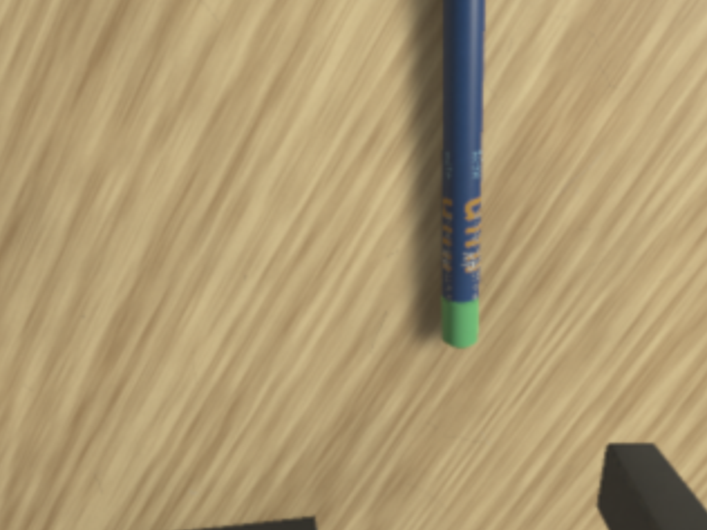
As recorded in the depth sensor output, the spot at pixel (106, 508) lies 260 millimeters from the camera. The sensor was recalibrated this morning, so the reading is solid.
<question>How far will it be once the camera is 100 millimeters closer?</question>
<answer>160 millimeters</answer>
